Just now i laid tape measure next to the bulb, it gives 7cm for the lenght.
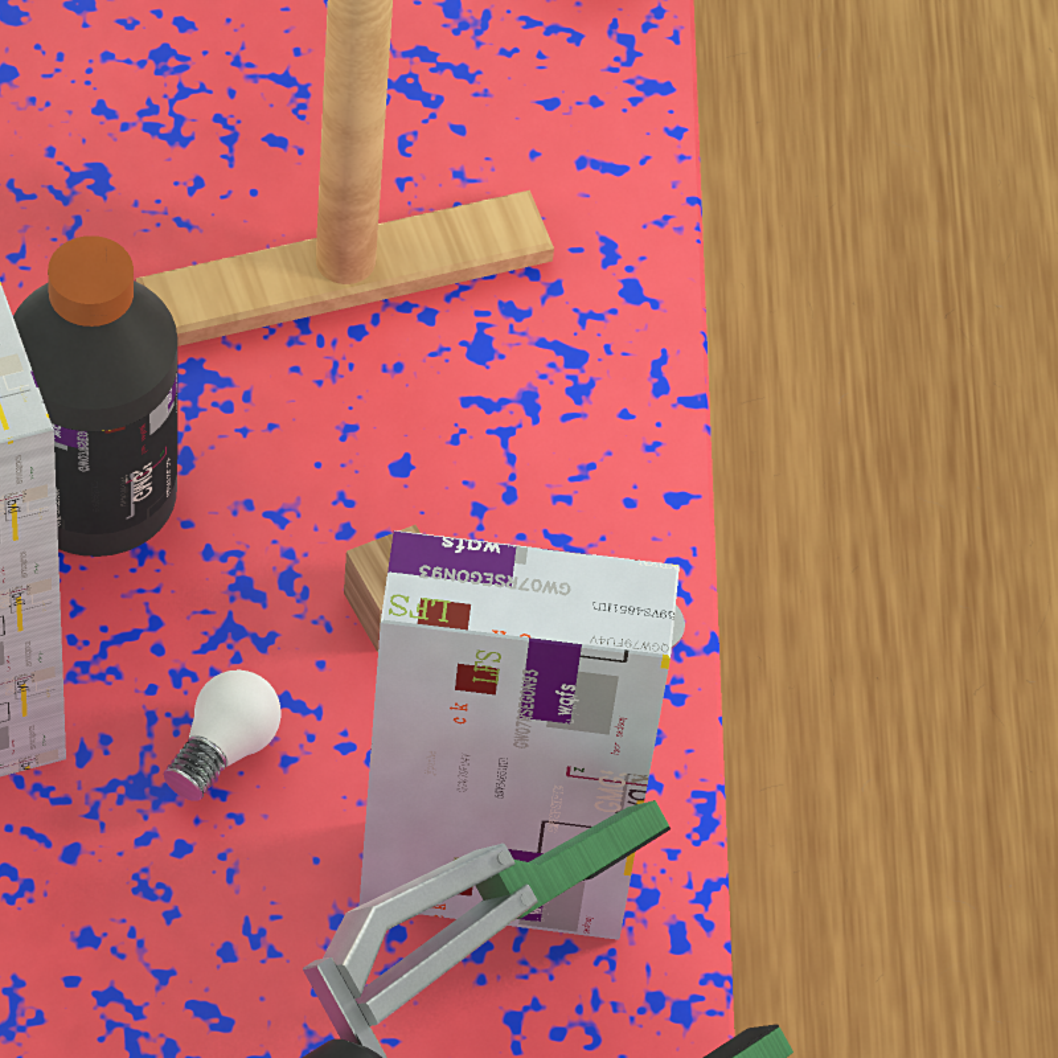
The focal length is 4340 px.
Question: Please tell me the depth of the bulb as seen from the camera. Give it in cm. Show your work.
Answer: Actual span = 7.0 cm (given)
Edges: (164, 773), (270, 686)
Apparent span = sqrt((270 - 164)^2 + (773 - 686)^2) = 137 px
Depth = focal length * actual span / apparent span = 4340 * 7.0 / 137 = 221.8 cm
